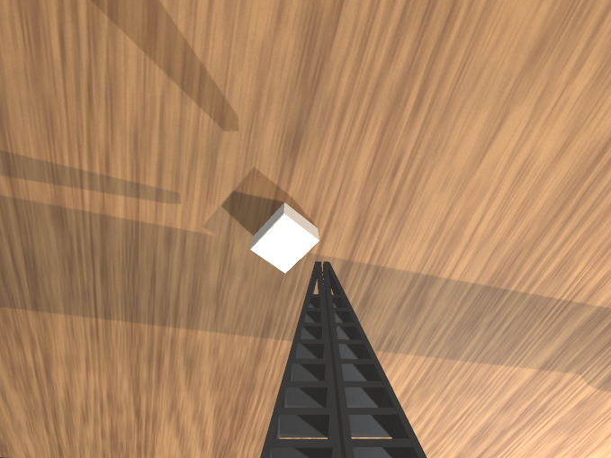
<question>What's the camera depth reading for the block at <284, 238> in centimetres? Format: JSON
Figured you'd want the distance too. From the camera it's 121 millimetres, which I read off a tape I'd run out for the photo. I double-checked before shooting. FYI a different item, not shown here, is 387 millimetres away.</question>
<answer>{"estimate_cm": 12.1}</answer>
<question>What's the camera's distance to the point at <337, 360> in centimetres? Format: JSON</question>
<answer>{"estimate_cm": 6.8}</answer>
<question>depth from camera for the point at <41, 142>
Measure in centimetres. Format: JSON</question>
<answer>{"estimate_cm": 11.2}</answer>
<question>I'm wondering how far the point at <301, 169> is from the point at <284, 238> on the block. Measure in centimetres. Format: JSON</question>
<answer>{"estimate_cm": 2.8}</answer>
